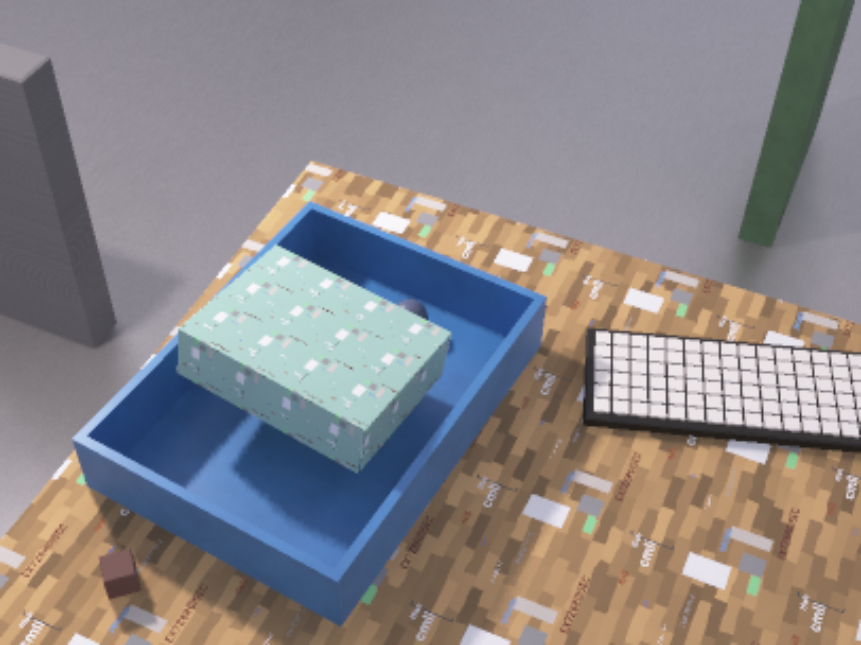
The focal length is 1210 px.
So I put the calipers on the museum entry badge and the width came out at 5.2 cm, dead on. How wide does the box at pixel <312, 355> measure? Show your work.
Distance: about 118.4 cm
Edge pixels: (215, 297), (413, 408)
Size in the image = sqrt((413 - 215)^2 + (408 - 297)^2) = 227 px
True size = distance * size in the image / focal length = 118.4 * 227 / 1210 = 22.2 cm
